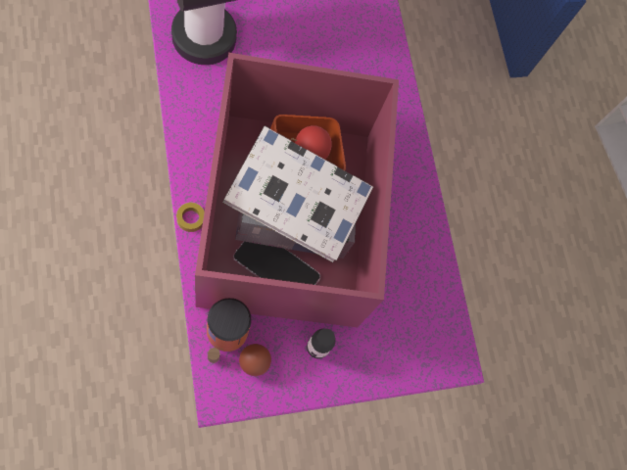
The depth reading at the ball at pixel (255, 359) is 1.3 metres.
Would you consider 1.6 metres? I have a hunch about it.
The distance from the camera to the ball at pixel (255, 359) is 1.3 metres.
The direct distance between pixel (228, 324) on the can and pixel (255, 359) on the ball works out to 0.1 metres.
